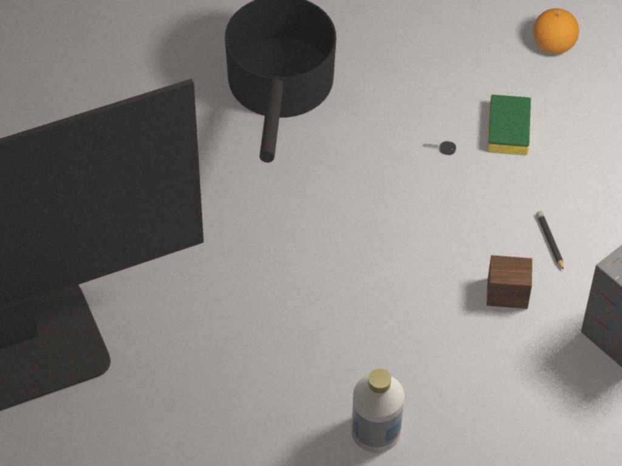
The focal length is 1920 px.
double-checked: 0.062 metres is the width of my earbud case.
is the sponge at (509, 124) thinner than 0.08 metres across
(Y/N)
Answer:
Y
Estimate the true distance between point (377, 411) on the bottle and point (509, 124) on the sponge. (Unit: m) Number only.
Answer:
0.59
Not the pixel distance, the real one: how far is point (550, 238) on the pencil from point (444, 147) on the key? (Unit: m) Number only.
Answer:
0.23
